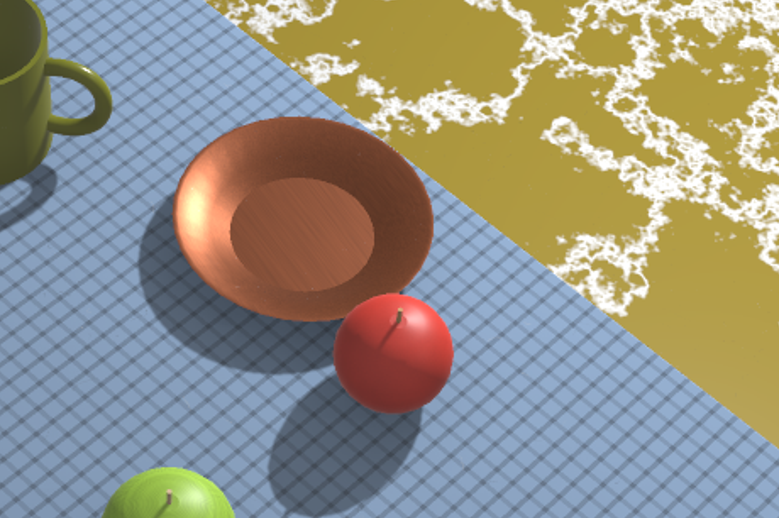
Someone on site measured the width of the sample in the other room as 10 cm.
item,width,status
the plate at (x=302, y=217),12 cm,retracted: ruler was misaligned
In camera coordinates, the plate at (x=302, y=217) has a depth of 125 cm.
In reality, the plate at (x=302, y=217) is 14 cm wide.
